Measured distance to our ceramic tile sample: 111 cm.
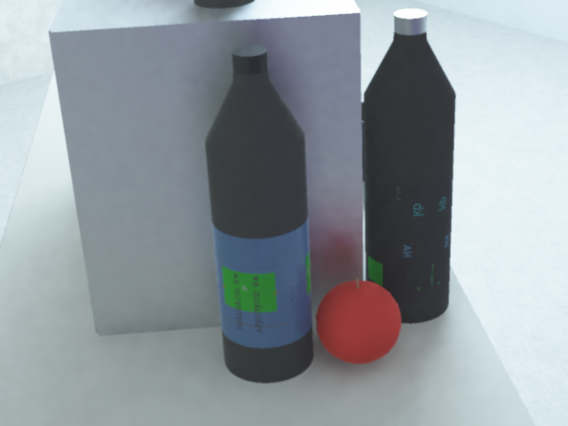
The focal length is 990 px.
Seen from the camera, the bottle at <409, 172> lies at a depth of 94 cm.
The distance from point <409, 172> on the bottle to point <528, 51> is 385 cm.
